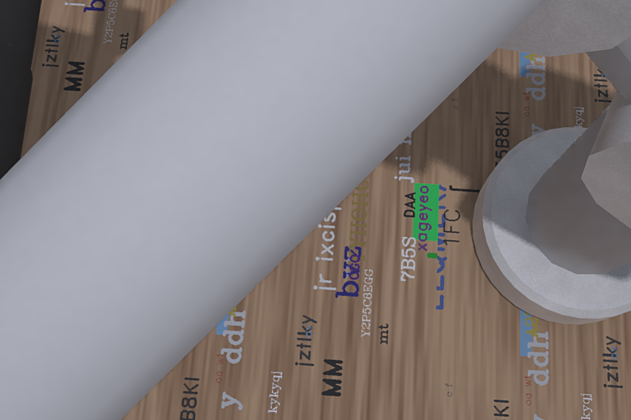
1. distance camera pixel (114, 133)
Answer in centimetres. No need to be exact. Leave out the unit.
16
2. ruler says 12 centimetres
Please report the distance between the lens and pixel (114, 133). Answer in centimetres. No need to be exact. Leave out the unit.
12
